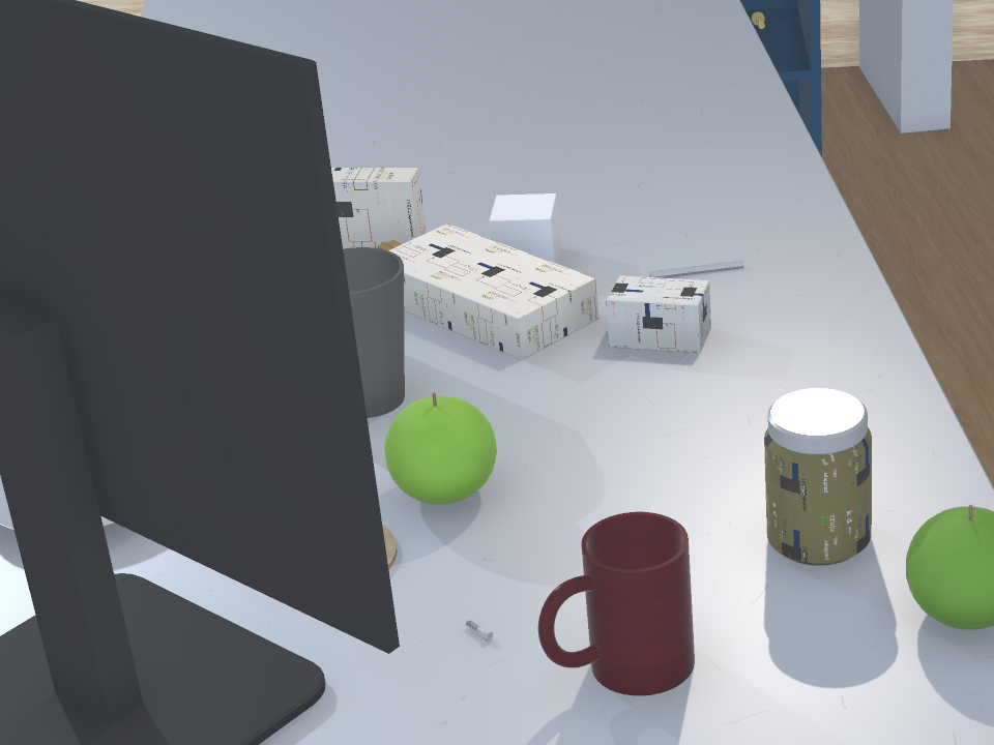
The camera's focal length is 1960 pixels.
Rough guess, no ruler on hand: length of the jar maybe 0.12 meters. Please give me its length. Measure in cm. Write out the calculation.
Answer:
Distance ≈ 132.2 cm
Opposite edges: (817, 388), (817, 565)
Size in pixels = 565 - 388 = 177 px
Actual size = distance · size in pixels / focal length = 132.2 · 177 / 1960 = 11.9 cm
